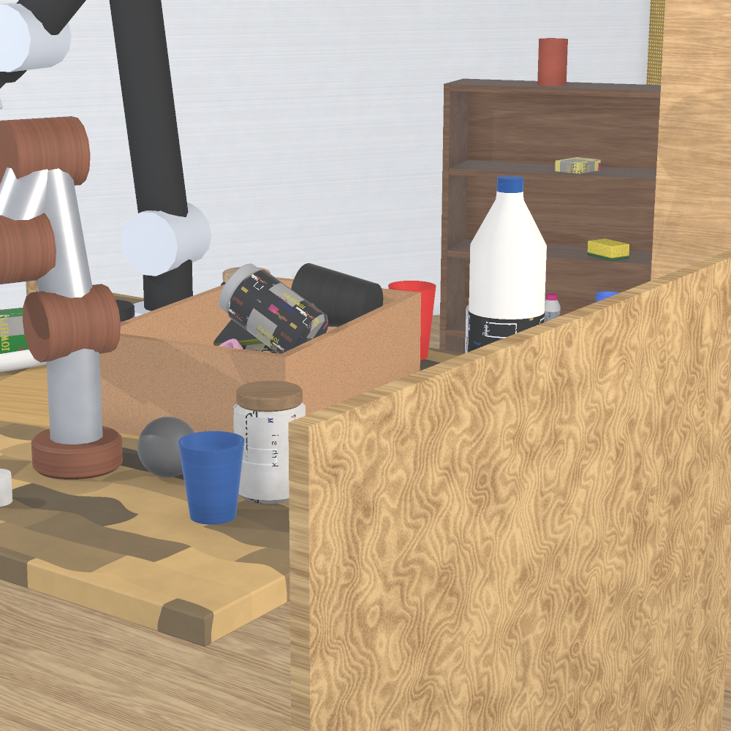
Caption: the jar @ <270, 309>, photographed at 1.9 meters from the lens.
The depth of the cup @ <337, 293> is 2.08 meters.
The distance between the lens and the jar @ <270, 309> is 1.9 meters.
